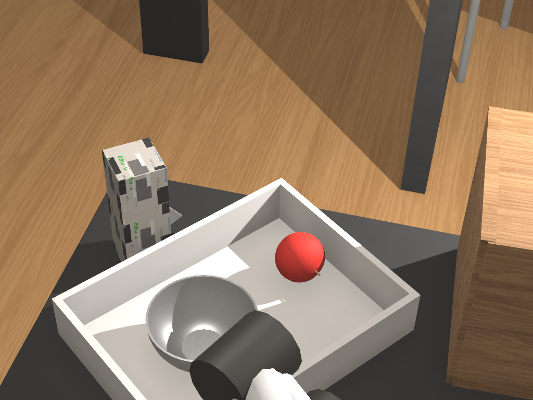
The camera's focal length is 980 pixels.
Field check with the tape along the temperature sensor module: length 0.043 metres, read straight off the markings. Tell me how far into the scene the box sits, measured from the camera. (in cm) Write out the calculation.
Real size ≈ 16.0 cm
Endpoints: (132, 142), (145, 249)
Apparent size = √((145 - 132)² + (249 - 142)²) = 108 px
Depth = focal length × real size / apparent size = 980 × 16.0 / 108 = 145.2 cm
